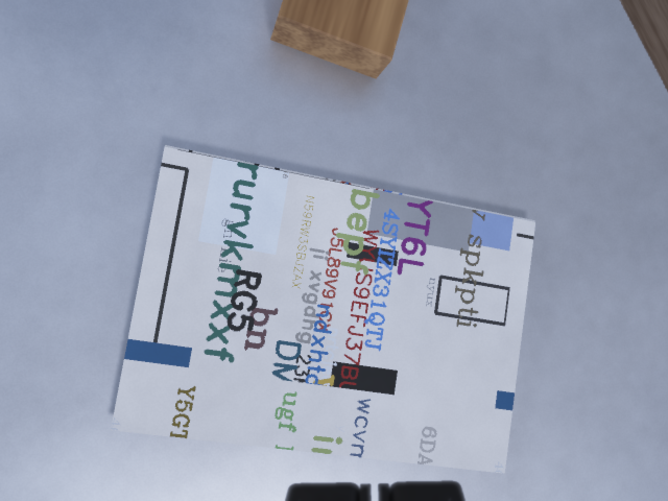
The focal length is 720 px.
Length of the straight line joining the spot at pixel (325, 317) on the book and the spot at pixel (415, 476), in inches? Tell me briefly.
About 3.4 inches, straight-line.
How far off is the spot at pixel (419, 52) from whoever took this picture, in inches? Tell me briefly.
About 13.6 inches.
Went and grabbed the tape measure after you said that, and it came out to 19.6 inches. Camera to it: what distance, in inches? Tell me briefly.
Depth: 19.6 inches.
